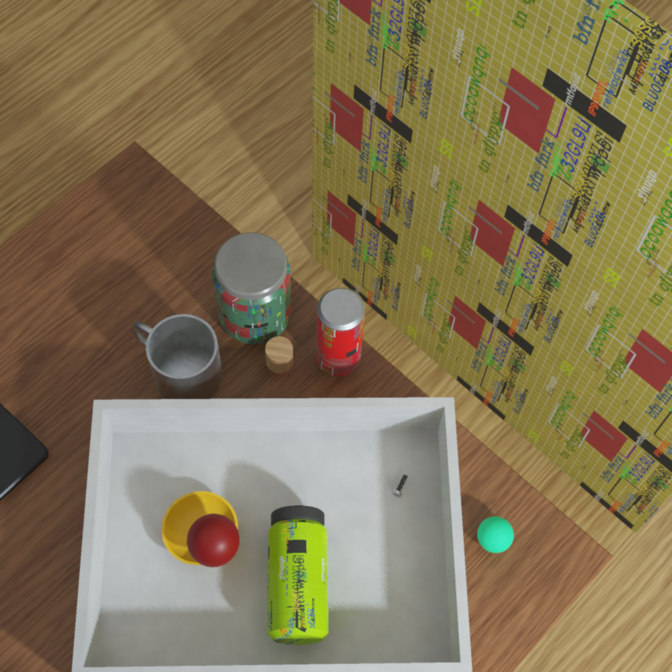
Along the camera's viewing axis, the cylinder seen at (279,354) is 1.35 metres out.
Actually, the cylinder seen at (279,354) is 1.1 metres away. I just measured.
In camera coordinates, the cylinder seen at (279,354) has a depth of 1.1 metres.
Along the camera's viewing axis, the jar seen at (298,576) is 0.98 metres out.
